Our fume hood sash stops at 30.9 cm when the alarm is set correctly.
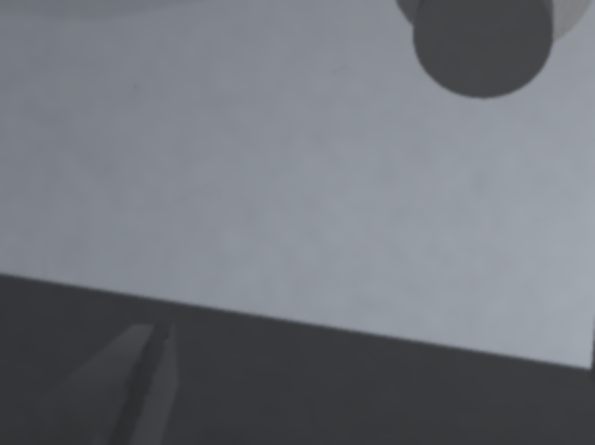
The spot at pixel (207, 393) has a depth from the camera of 179.6 cm.
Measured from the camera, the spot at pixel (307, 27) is 34 cm away.
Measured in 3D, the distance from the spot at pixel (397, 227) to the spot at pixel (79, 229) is 16.1 cm.
